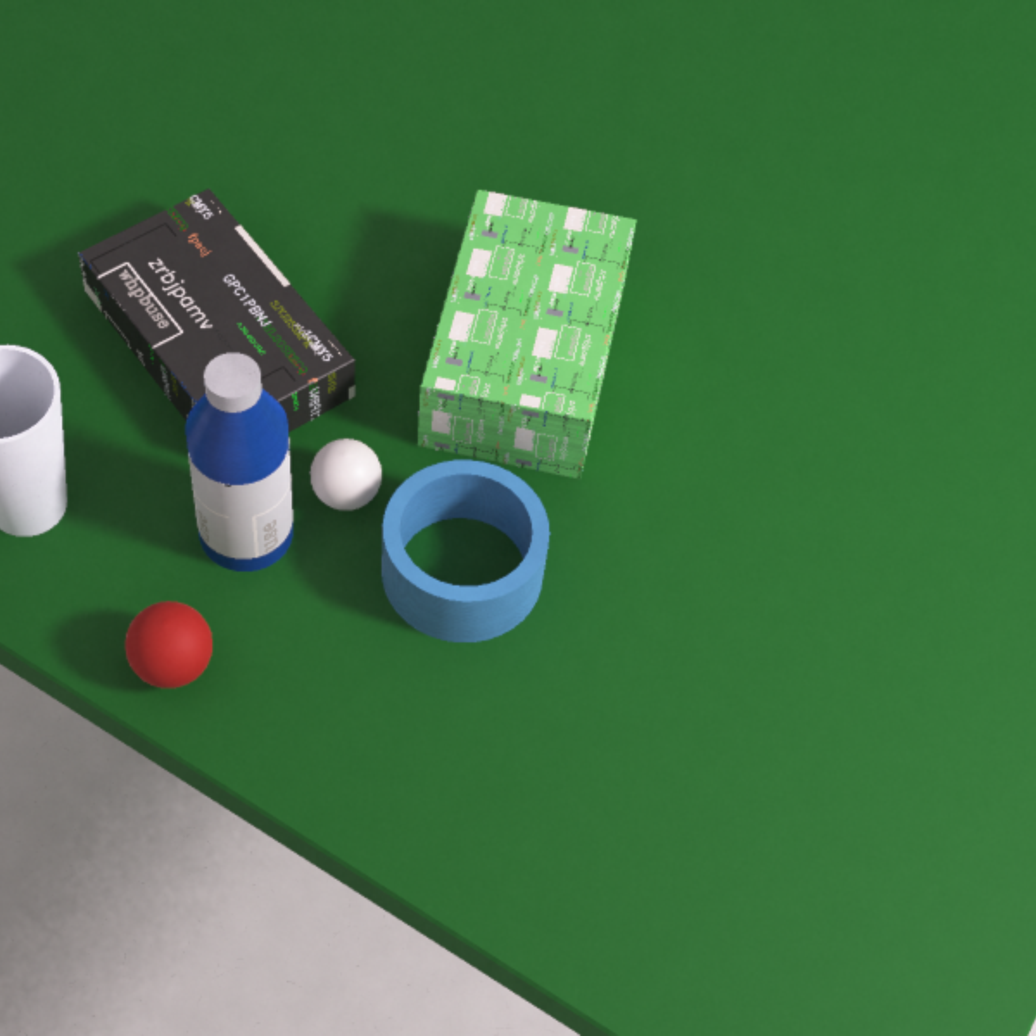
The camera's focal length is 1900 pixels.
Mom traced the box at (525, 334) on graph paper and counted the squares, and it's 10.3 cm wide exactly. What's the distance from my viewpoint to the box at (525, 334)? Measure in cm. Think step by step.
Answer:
Physical size = 10.3 cm (as stated)
Edges: (442, 313), (609, 351)
Size in pixels = sqrt((609 - 442)**2 + (351 - 313)**2) = 171 px
Depth = focal length * physical size / size in pixels = 1900 * 10.3 / 171 = 114.4 cm
